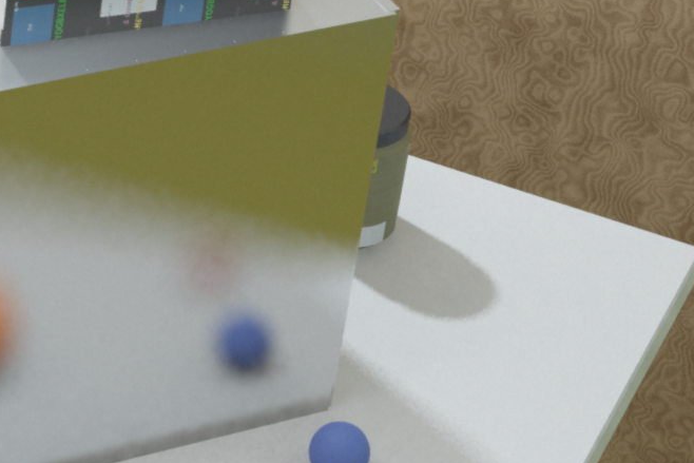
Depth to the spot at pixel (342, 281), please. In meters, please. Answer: 2.61m
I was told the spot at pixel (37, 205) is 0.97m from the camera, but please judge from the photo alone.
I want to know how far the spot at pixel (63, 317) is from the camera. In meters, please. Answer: 2.5m
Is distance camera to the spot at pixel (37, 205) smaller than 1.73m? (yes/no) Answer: no
